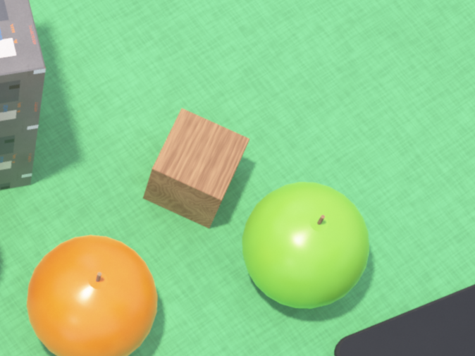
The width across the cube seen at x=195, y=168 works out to 4.7 centimeters.
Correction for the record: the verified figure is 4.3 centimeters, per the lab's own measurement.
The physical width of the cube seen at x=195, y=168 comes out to 4.3 centimeters.
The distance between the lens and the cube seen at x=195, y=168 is 82.7 centimeters.
